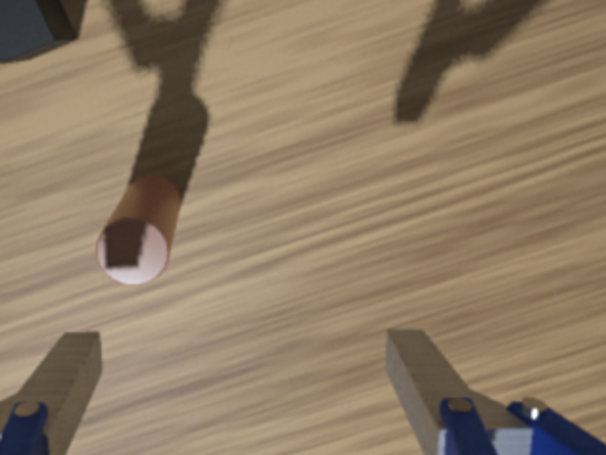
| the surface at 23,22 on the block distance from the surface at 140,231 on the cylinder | 7.6 cm |
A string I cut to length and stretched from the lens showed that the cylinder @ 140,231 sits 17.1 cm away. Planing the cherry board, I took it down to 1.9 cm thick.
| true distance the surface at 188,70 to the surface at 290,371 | 13.7 cm |
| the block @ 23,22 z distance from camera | 16.5 cm |
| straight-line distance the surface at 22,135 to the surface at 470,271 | 19.3 cm |
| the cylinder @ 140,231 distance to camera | 17.1 cm |
